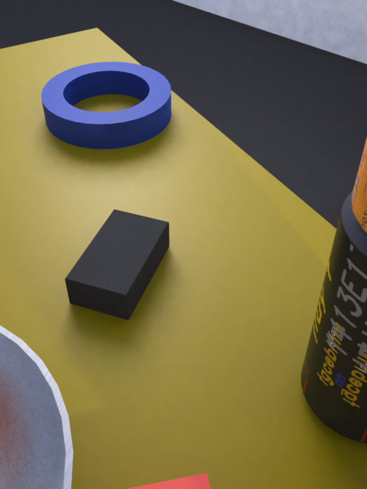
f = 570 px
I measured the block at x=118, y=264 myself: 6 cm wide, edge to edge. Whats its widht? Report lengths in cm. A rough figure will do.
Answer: 6 cm.
